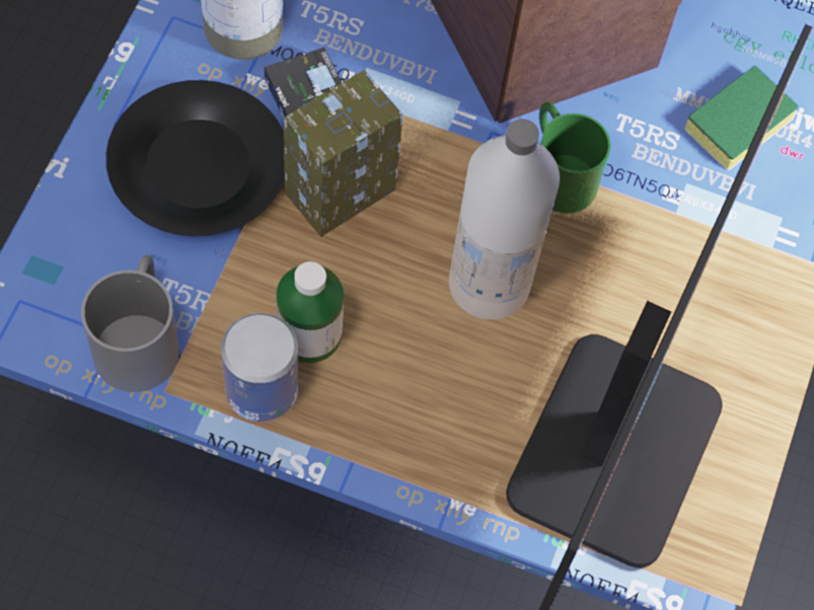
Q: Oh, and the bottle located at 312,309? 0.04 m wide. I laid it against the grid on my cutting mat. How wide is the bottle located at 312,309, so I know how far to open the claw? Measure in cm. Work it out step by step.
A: Real size = 4.0 cm, as given
Answer: 4.0 cm
